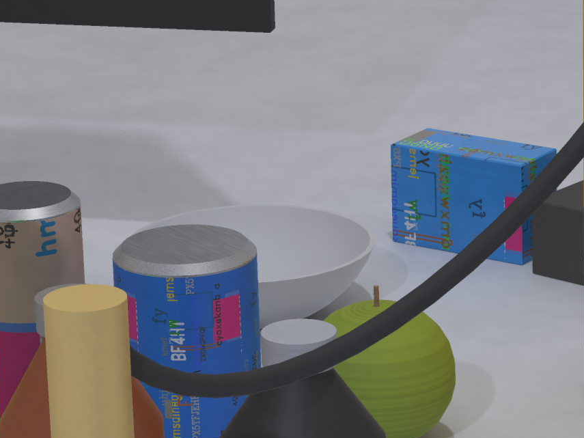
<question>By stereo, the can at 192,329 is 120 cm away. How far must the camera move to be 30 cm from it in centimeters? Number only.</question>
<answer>90</answer>
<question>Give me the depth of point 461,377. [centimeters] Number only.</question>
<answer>135.9</answer>
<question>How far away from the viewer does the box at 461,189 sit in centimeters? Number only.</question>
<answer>150.5</answer>
